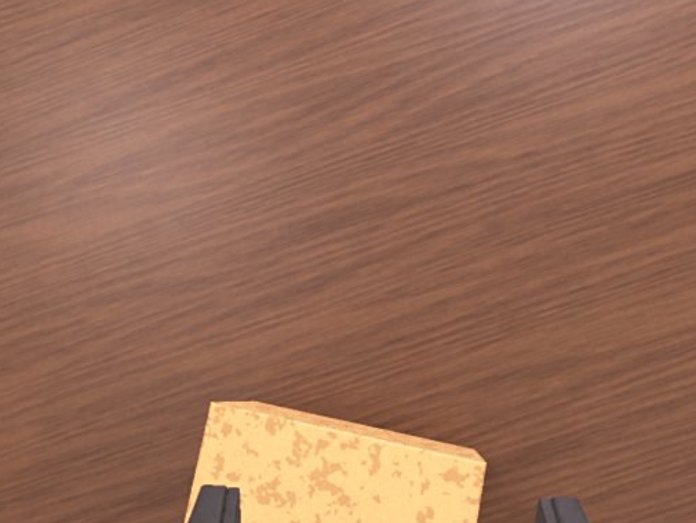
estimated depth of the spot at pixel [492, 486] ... 319 mm.
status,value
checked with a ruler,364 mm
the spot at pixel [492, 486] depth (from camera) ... 364 mm.
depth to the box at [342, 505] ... 292 mm.
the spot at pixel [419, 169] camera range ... 389 mm.
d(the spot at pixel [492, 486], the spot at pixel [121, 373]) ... 176 mm.
